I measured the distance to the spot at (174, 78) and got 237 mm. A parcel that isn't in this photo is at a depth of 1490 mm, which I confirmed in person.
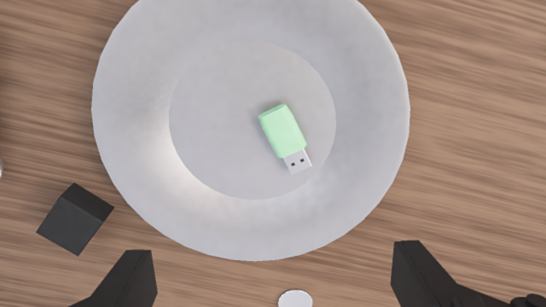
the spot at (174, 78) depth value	237 mm
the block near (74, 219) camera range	262 mm
